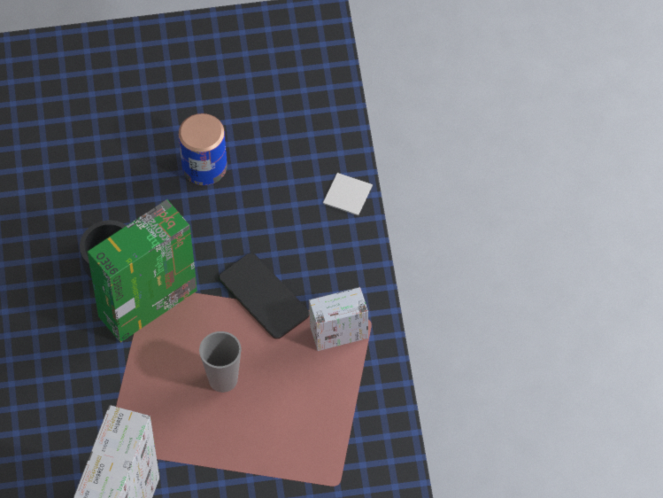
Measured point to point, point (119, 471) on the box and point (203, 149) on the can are 2.1 feet apart.
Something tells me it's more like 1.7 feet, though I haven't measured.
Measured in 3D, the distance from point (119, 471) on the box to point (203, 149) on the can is 2.1 feet.
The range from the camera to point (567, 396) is 17.3 feet.
